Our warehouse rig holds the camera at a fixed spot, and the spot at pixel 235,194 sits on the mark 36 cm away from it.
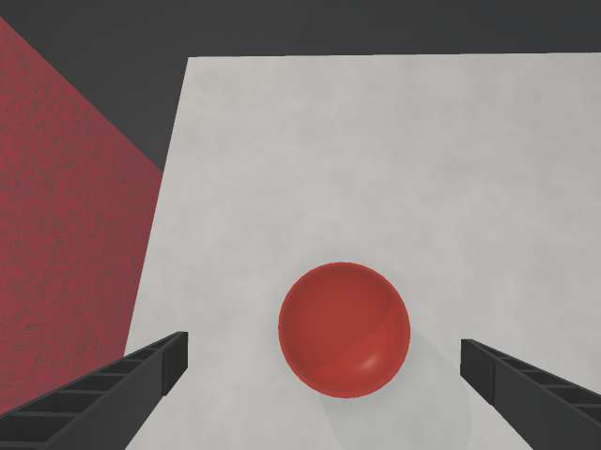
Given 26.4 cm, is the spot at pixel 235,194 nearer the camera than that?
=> no
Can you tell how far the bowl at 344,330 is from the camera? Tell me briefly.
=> 30.6 cm.
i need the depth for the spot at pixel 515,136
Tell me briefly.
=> 34.9 cm.
